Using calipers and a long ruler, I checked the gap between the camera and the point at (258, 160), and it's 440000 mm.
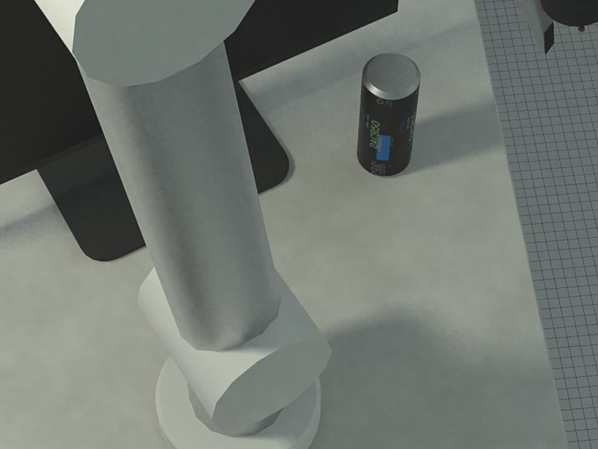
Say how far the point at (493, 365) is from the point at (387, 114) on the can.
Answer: 247 mm
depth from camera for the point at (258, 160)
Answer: That 440000 mm doesn't fit this picture. I'd estimate 1452 mm.
